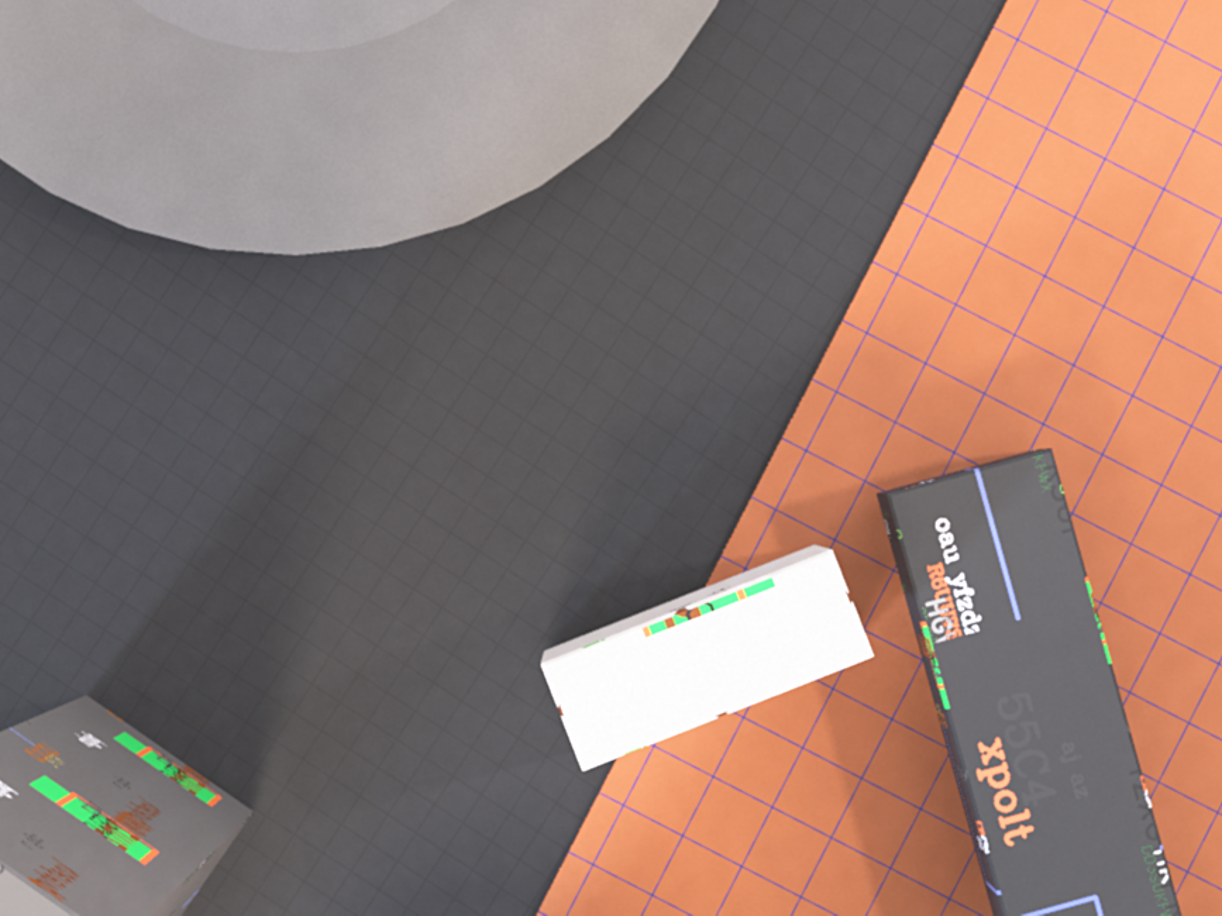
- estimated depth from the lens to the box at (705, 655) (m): 0.94
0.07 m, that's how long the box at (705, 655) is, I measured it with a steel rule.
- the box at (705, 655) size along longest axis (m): 0.07
